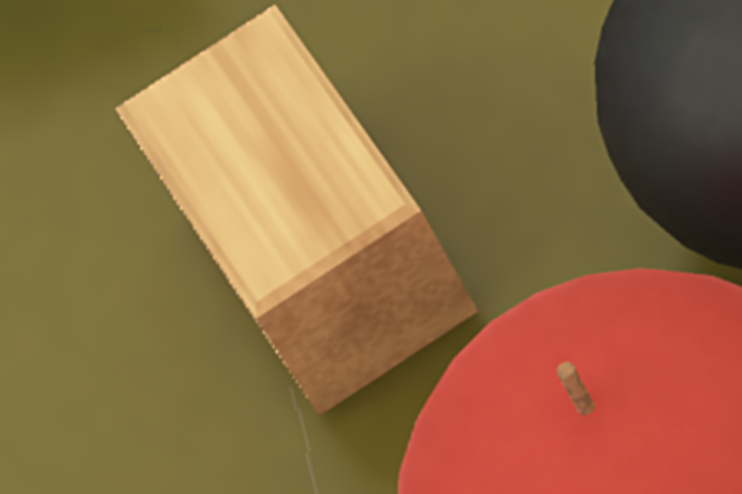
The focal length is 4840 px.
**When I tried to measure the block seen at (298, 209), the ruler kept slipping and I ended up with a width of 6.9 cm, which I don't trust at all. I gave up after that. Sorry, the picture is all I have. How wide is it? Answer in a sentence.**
Edge to edge, the block seen at (298, 209) spans 2.9 cm.

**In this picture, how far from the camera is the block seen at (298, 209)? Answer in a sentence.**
The range from the camera to the block seen at (298, 209) is 71.5 cm.

